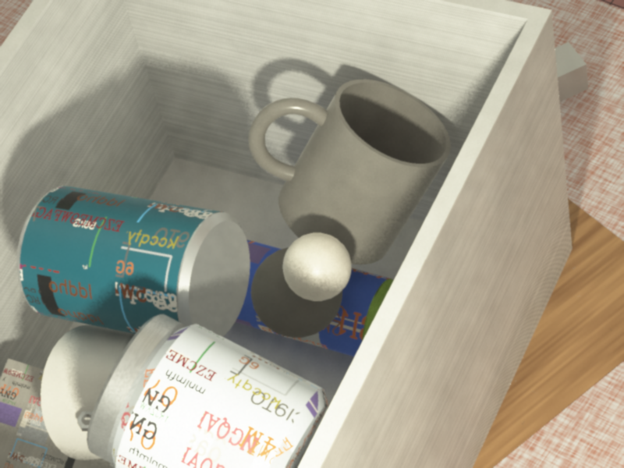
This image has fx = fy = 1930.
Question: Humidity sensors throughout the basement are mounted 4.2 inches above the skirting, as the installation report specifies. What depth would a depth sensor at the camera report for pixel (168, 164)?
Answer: 52.9 inches

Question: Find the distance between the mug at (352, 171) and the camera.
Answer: 44.4 inches

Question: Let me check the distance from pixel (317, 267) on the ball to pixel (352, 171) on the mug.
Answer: 2.5 inches

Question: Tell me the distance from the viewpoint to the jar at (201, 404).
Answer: 36.7 inches

